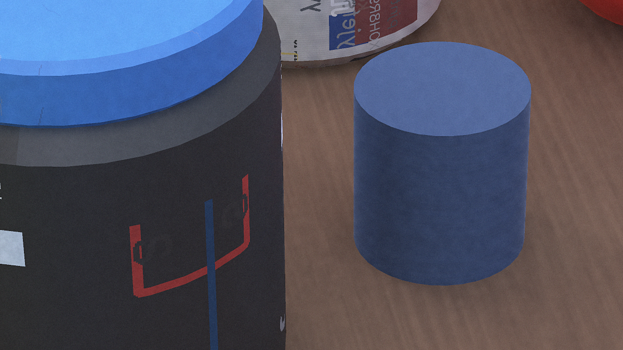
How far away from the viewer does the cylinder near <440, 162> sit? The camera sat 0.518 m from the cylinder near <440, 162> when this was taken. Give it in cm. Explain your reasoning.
Depth = 51.8 cm, as given
So the depth is 51.8 cm.
